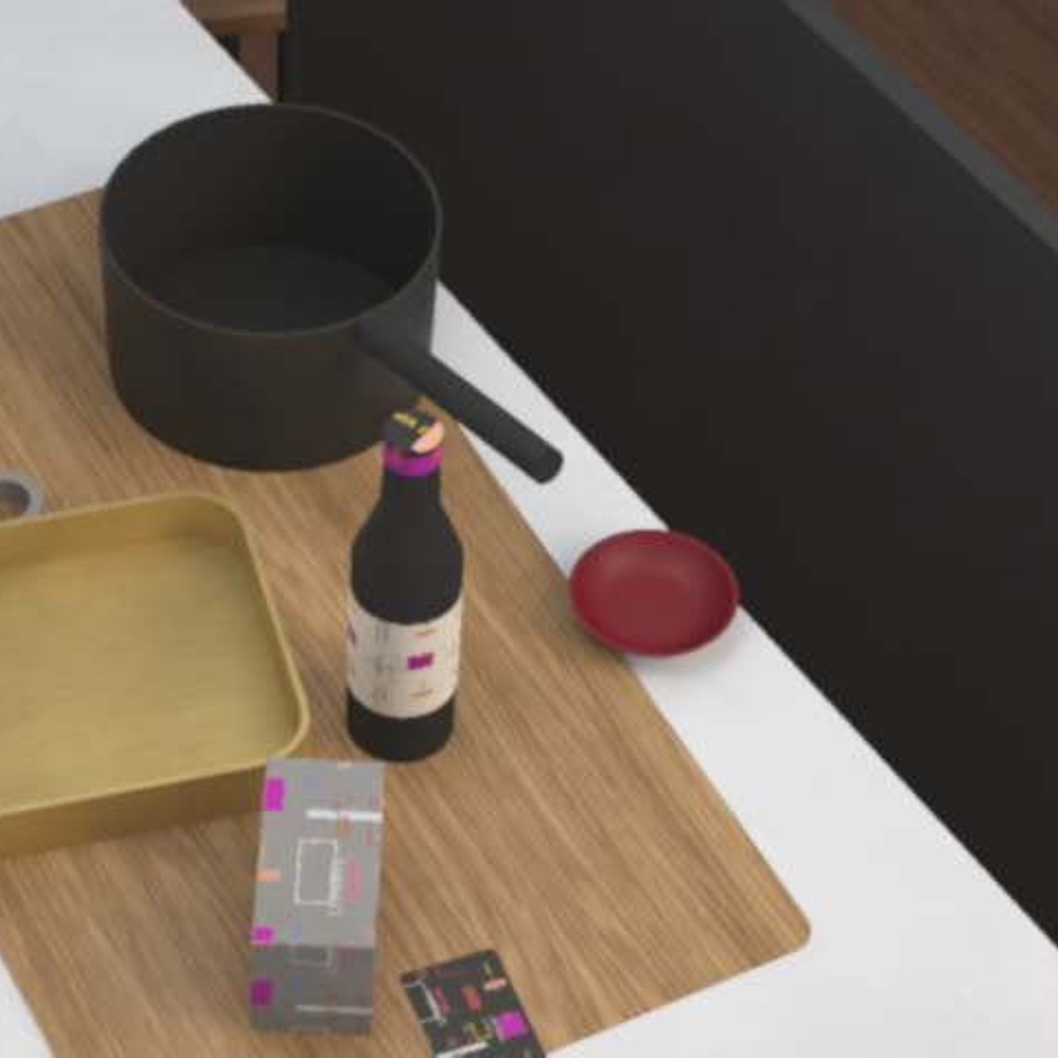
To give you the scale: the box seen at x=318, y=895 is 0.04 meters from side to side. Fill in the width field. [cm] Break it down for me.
True size = 4.0 cm (given)
There's nothing to calculate: the width is 4.0 cm.
